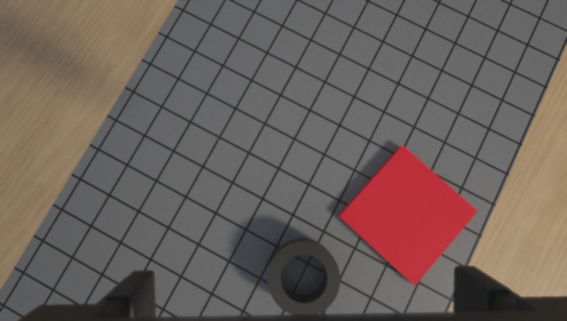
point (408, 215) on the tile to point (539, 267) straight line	105 millimetres
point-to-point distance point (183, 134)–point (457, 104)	216 millimetres
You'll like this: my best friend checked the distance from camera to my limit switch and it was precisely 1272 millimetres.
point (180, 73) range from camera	250 millimetres
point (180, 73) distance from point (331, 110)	124 millimetres
